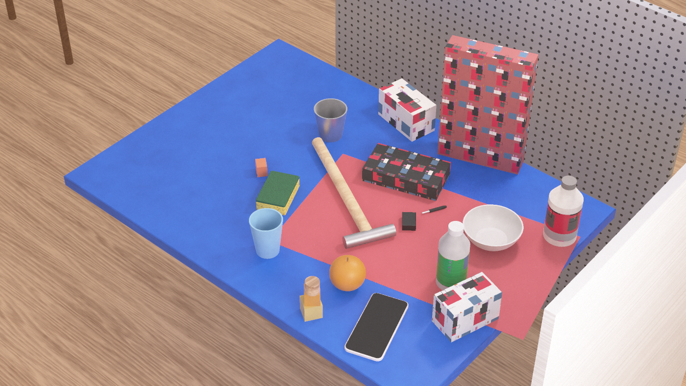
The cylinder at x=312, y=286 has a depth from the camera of 220 cm.
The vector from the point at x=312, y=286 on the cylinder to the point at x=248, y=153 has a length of 53 cm.
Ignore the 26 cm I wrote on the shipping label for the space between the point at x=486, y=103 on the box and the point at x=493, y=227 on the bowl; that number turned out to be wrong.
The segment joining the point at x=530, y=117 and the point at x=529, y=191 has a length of 37 cm.
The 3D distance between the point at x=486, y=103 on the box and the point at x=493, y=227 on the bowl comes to 27 cm.
